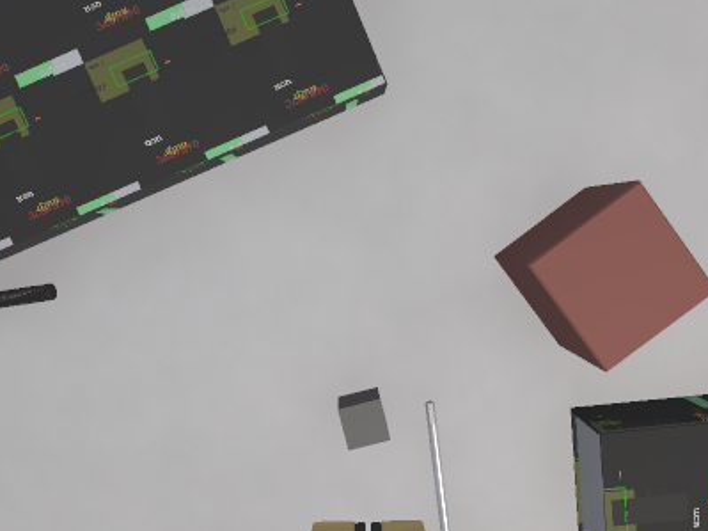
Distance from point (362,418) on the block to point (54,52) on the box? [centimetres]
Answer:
Approximately 20.7 centimeters.
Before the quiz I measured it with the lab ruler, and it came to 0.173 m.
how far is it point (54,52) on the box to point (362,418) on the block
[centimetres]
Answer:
Straight line: 17.3 centimeters.
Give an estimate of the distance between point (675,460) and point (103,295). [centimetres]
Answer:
Straight line: 22.5 centimeters.
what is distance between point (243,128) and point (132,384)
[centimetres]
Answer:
11.2 centimeters
